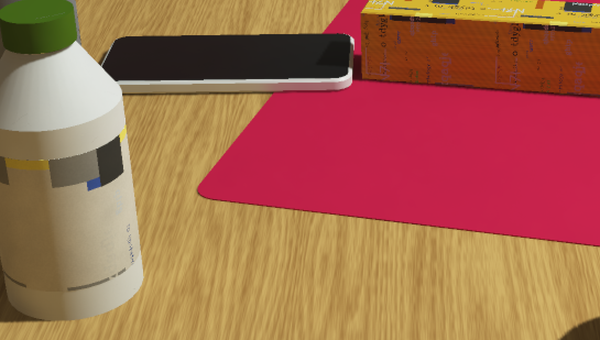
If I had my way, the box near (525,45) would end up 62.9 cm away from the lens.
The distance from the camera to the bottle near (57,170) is 53.1 cm.
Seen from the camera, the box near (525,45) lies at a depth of 73.7 cm.
